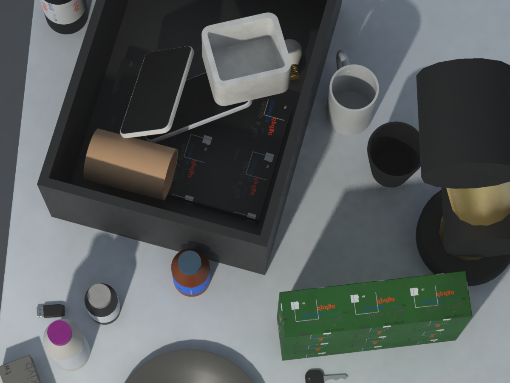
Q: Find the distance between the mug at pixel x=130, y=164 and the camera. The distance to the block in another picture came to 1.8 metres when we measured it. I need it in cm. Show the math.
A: Actual size ~ 6.8 cm
Endpoints: (123, 190), (136, 138)
Size in pixels = sqrt((136 - 123)**2 + (190 - 138)**2) = 54 px
Focal length ~ 1720 px
Distance from the camera = focal length * actual size / size in pixels = 1720 * 6.8 / 54 = 216.6 cm
